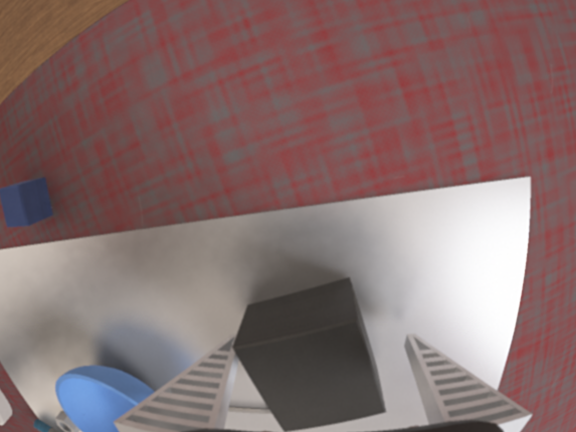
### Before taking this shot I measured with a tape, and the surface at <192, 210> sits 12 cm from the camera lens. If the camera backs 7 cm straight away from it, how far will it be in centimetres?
It works out to 19 cm.

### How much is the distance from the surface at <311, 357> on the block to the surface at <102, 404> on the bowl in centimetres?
I get 15.6 cm.

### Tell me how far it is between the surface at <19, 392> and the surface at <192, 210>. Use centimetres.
I get 26.7 cm.

